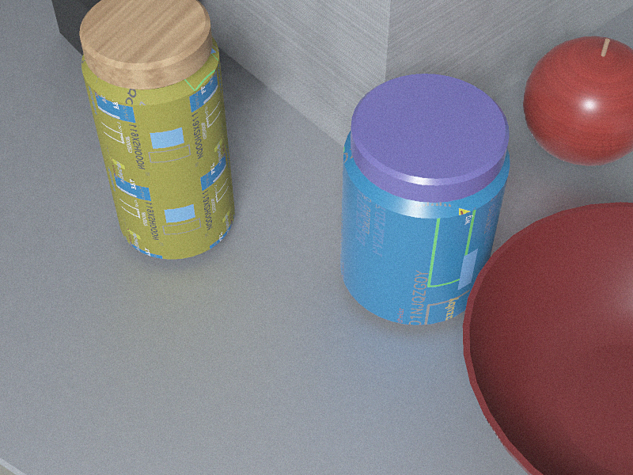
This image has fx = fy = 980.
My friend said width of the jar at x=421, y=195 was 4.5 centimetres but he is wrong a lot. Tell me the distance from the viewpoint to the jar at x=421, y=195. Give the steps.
True size ≈ 7.3 cm
Edge pixels: (342, 181), (498, 216)
Size in the image = √((498 - 342)² + (216 - 181)²) = 160 px
Distance = focal length × true size / size in the image = 980 × 7.3 / 160 = 44.7 cm
